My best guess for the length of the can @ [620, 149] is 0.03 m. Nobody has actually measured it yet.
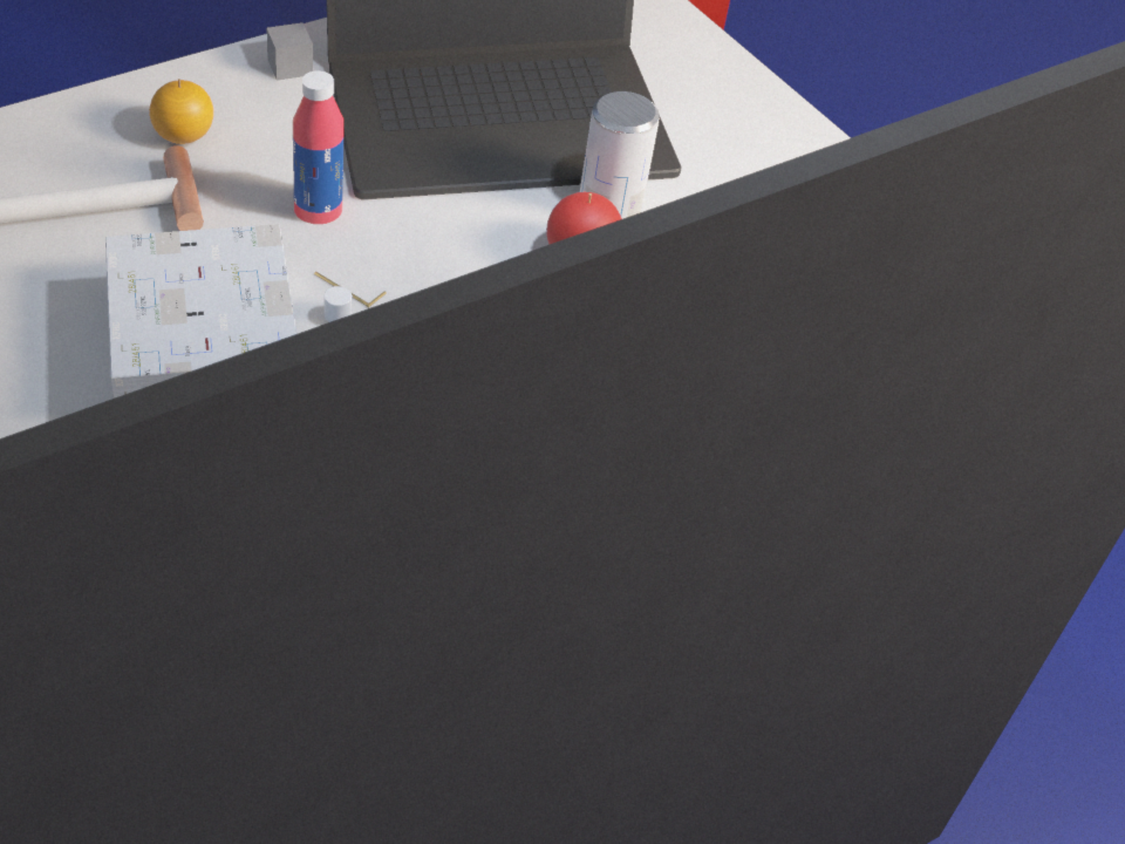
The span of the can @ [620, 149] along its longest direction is 0.11 m.
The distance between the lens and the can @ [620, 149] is 1.54 m.
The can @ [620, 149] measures 0.06 m across.
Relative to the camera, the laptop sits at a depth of 1.74 m.
